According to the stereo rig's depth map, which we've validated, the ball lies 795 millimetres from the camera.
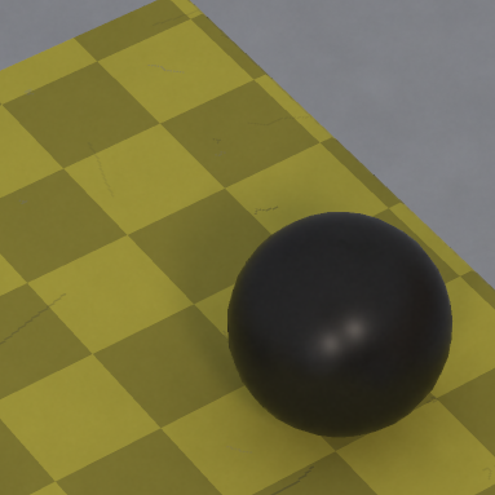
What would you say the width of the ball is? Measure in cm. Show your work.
Depth = 79.5 cm (given)
Opposite edges: (228, 325), (451, 325)
Size in the image = 451 - 228 = 223 px
Focal length ≈ 3520 px
True size = depth × size in the image / focal length = 79.5 × 223 / 3520 = 5.0 cm
